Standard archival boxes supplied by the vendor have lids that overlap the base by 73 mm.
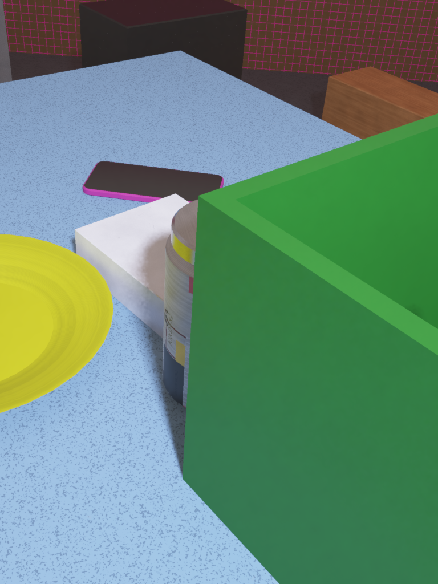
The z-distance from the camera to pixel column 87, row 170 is 805 mm.
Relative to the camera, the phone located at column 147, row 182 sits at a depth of 775 mm.
